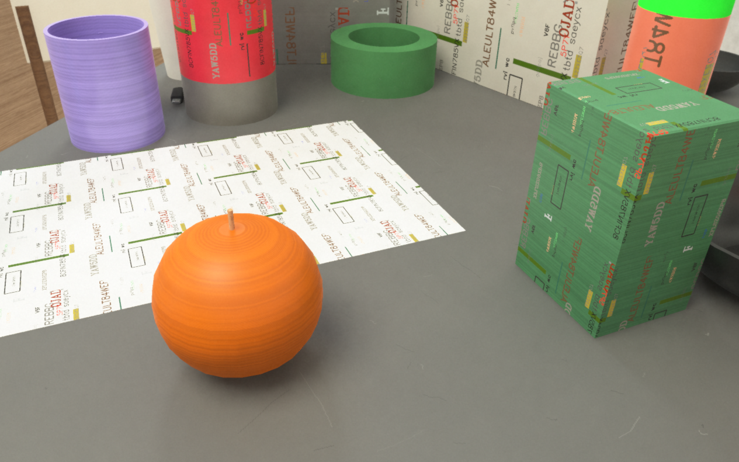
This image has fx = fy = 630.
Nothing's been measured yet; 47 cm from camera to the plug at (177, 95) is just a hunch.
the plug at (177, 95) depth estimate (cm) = 61.6
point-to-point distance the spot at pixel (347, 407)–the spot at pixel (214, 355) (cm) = 6.9
